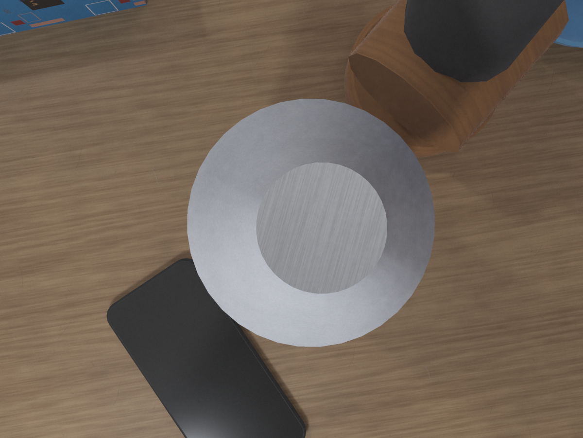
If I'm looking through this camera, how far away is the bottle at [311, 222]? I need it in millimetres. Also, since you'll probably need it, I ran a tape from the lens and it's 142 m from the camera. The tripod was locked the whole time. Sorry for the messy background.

142 m can't be right. It looks like about 142 mm.

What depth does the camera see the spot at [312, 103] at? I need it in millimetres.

around 216 mm

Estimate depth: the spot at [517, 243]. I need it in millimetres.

around 453 mm

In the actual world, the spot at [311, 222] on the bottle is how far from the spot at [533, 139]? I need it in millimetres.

around 360 mm

